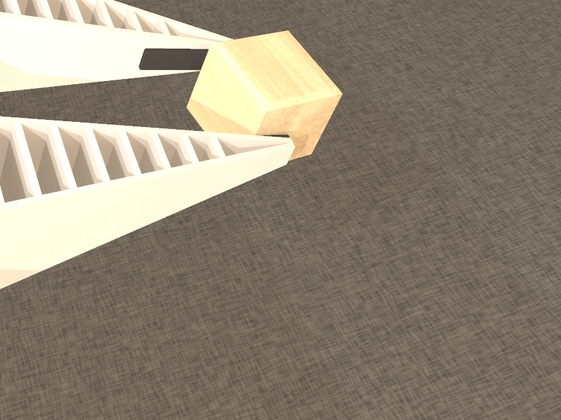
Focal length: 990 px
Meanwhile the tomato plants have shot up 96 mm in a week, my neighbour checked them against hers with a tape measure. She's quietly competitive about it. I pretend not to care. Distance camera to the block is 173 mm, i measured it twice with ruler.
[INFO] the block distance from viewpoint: 173 mm.
